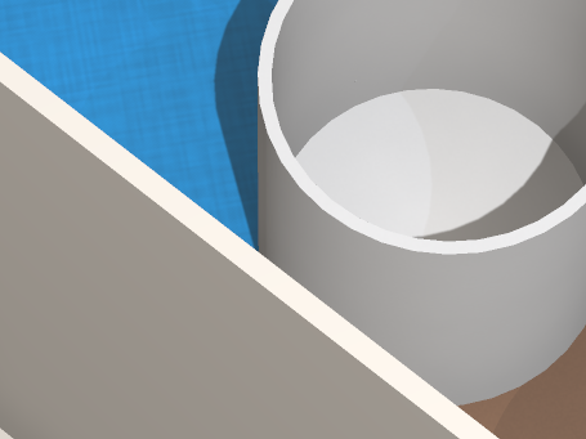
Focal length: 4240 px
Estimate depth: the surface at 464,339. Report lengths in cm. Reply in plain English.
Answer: I'd estimate 95.5 centimeters.
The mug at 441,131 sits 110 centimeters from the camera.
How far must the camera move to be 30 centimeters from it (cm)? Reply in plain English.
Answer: It works out to 80 centimeters.
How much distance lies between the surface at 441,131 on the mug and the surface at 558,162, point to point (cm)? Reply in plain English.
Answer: 3.2 centimeters
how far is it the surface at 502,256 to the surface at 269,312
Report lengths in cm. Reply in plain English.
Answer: I get 15.5 centimeters.
